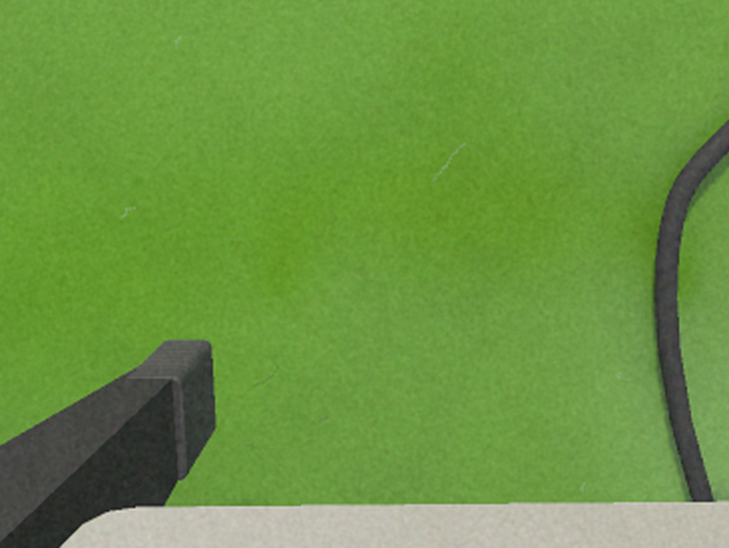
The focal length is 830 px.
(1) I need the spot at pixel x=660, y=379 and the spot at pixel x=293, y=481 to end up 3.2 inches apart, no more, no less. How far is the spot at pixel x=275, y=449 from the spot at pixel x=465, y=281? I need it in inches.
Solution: 2.4 inches
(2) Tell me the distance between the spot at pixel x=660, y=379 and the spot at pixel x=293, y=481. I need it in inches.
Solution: 3.6 inches
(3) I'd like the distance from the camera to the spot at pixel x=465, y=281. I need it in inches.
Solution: 7.5 inches
